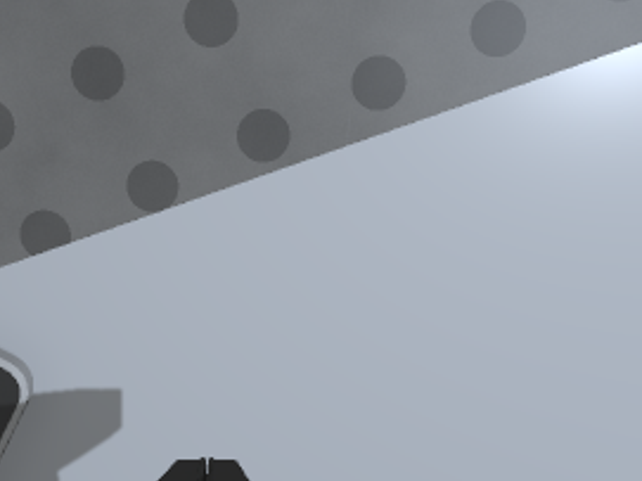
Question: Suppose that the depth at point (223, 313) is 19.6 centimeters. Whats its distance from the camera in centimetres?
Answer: 19.6

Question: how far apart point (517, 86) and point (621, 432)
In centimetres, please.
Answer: 12.1

